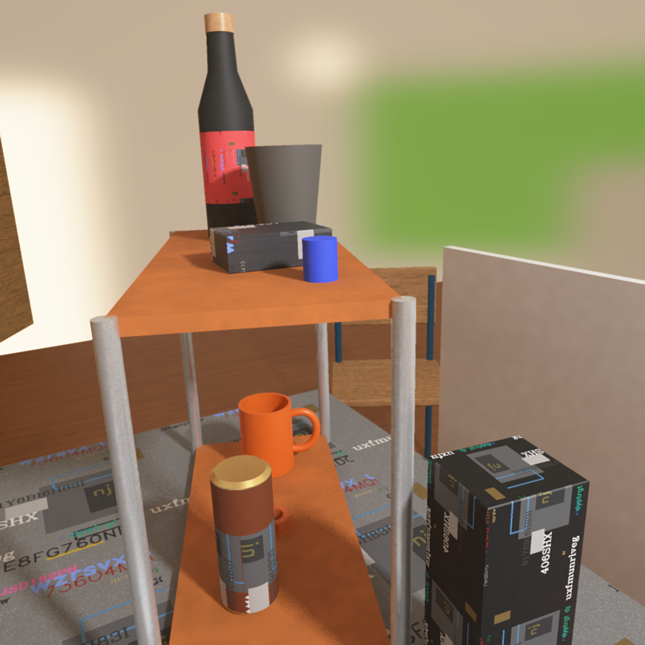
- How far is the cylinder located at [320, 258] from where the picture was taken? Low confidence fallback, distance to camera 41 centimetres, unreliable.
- It's 41.7 centimetres away.
